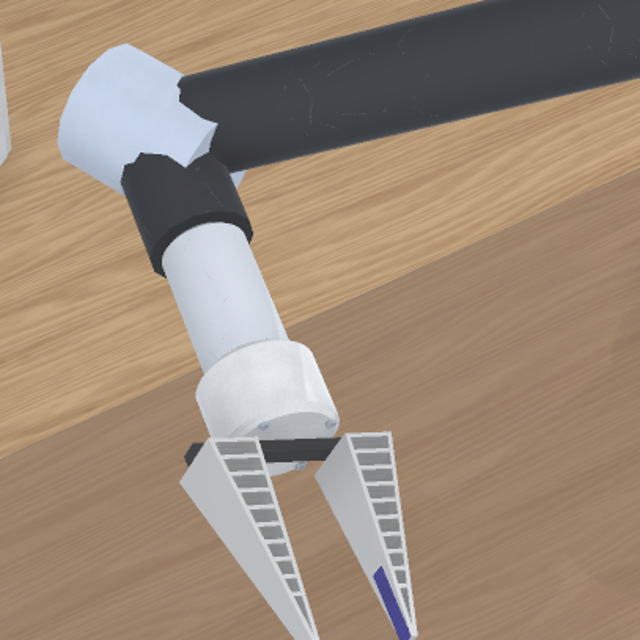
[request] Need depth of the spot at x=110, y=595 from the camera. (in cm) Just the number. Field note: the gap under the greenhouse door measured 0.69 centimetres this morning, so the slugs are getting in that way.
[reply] 112.9
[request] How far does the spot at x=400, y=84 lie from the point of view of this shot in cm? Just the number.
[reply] 99.1
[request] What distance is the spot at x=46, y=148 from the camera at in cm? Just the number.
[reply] 242.6
